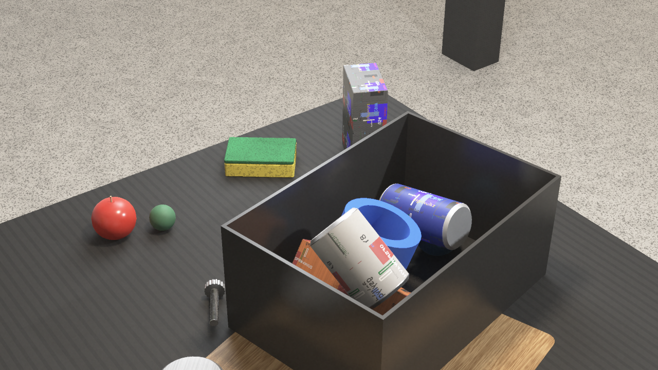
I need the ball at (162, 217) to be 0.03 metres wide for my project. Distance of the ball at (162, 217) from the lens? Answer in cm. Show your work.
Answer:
True size ≈ 3.9 cm
Opposite edges: (149, 217), (175, 217)
Size in pixels = 175 − 149 = 26 px
Focal length ≈ 990 px
Distance from the camera = focal length × true size ÷ size in pixels = 990 × 3.9 ÷ 26 = 148.5 cm
